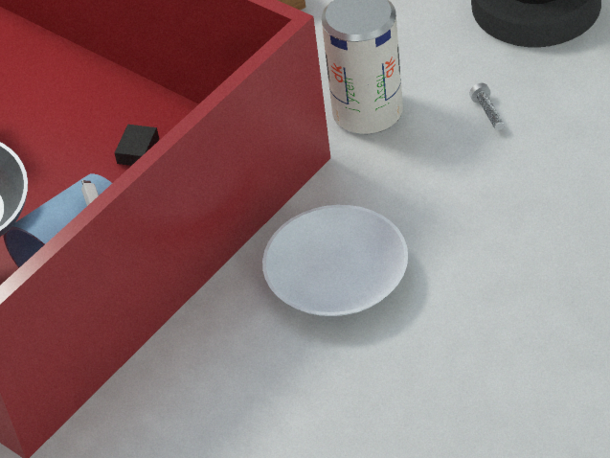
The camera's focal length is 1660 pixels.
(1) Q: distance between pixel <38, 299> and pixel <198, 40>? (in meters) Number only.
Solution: 0.36
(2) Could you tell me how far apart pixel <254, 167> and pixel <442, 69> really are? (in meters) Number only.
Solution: 0.26
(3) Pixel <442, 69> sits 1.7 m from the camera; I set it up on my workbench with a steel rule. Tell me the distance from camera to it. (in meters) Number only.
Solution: 1.7
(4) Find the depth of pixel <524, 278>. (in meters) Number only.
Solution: 1.5
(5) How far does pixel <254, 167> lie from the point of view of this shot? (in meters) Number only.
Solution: 1.52
